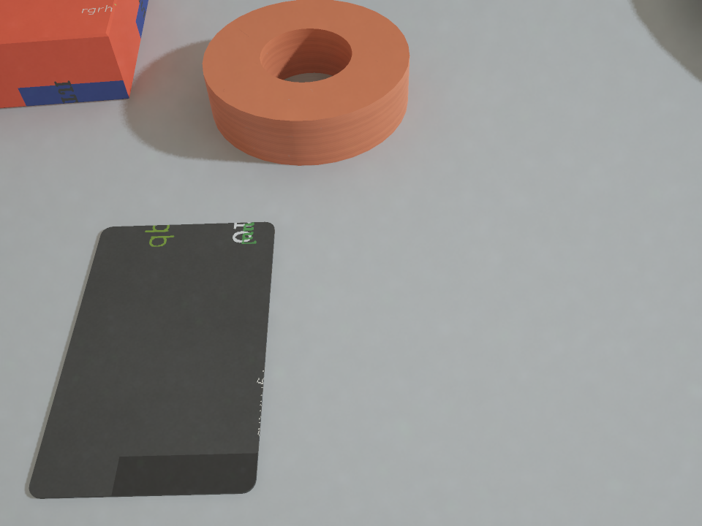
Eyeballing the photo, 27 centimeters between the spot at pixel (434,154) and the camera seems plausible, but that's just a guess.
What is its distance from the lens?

23.7 centimeters

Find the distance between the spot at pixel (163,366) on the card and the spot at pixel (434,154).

11.3 centimeters

